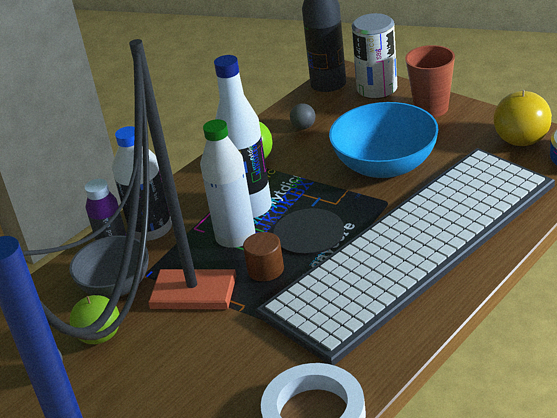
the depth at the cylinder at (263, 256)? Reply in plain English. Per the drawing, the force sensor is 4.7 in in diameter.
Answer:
The range from the camera to the cylinder at (263, 256) is 47.1 in.
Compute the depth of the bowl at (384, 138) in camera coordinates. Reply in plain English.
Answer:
The camera depth at the bowl at (384, 138) is 56.3 in.
